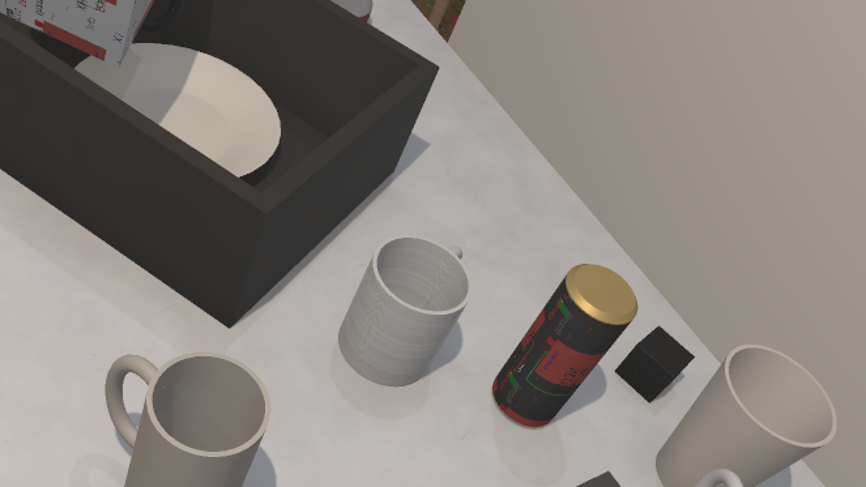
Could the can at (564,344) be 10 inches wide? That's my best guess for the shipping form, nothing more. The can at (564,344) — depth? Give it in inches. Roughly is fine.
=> 25 inches
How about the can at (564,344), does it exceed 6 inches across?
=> no
